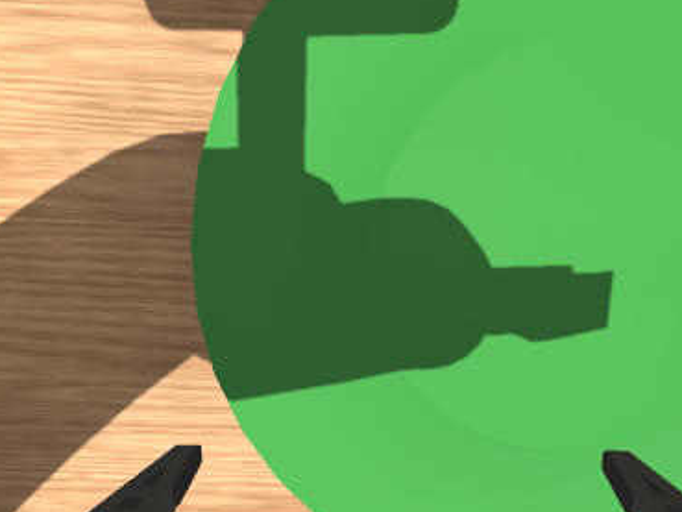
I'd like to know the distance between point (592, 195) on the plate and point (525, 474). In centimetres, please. 9.2
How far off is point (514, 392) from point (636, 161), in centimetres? 7.8
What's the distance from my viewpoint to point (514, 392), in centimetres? 18.1
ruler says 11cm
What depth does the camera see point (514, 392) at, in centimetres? 11
